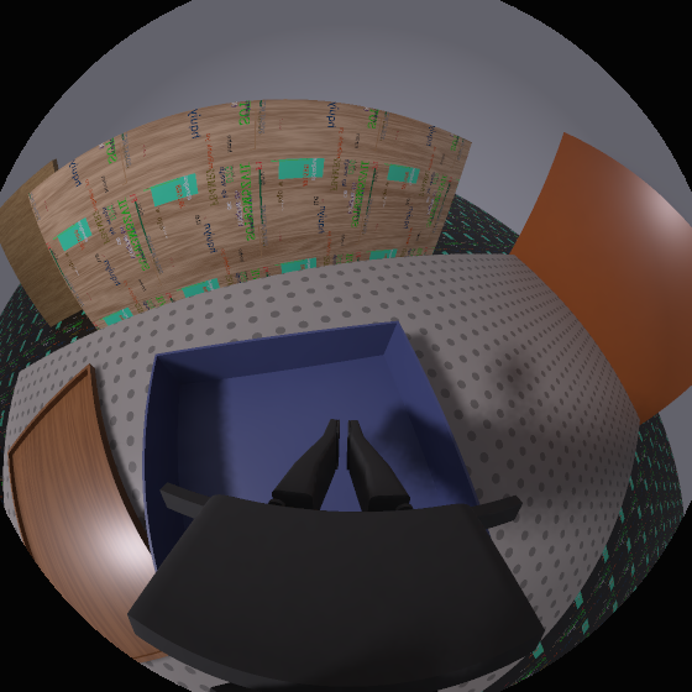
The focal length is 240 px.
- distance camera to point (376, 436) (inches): 6.5
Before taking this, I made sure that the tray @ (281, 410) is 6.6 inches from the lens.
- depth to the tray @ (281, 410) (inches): 6.6
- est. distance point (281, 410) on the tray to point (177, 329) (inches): 5.8
